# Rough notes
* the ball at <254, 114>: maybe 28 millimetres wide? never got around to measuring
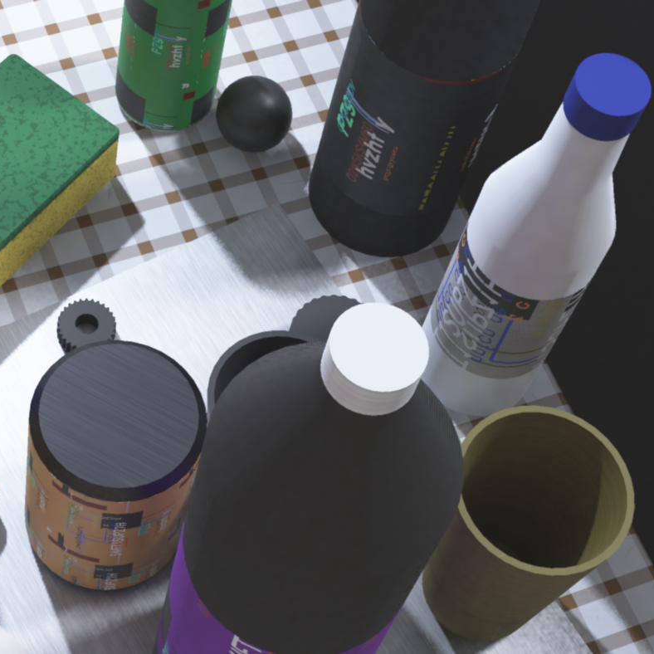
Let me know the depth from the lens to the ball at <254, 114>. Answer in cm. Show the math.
Real span ≈ 3.8 cm
Opposite edges: (227, 141), (280, 87)
Span in pixels = √((280 − 227)² + (141 − 87)²) = 76 px
Focal length ≈ 1790 px
Distance from the camera = focal length × real span ÷ span in pixels = 1790 × 3.8 ÷ 76 = 89.5 cm
